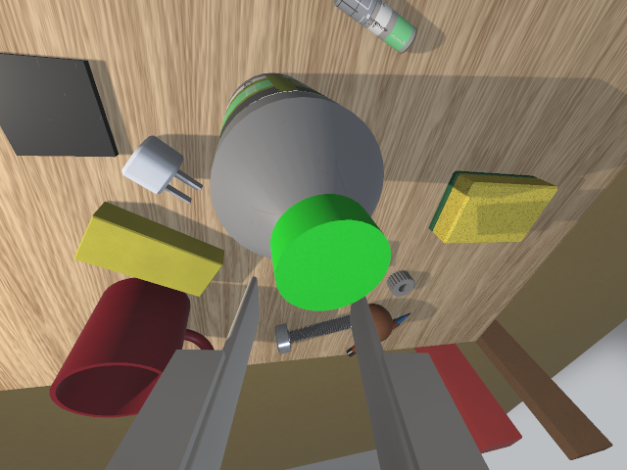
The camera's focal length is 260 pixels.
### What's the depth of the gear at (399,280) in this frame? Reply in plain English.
The gear at (399,280) sits about 0.286 m away.

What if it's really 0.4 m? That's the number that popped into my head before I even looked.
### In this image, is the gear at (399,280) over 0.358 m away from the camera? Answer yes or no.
No

